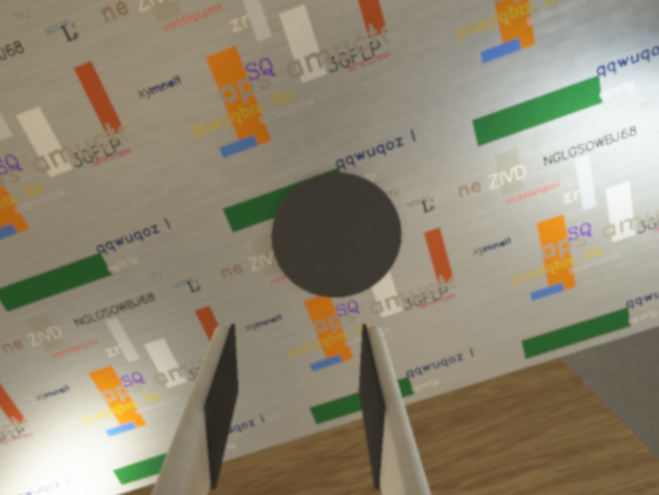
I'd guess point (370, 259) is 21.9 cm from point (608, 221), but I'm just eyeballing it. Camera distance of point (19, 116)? about 29.1 cm
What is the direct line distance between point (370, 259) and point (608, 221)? about 18.1 cm
